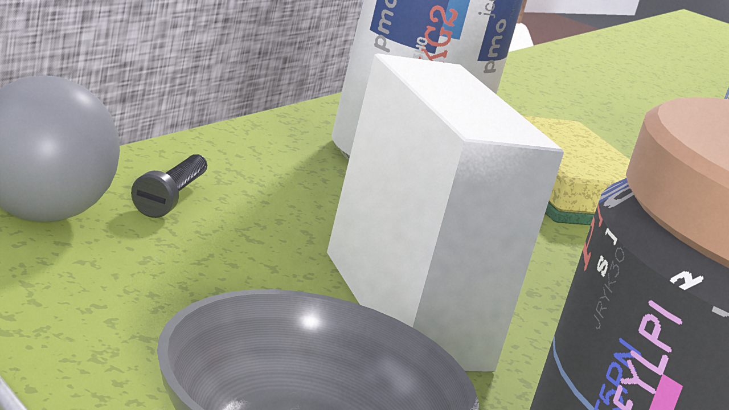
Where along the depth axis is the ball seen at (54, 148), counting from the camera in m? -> 0.423
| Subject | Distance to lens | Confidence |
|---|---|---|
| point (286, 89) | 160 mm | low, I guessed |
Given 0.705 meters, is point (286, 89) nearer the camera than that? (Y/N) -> N
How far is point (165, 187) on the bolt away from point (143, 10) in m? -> 0.508
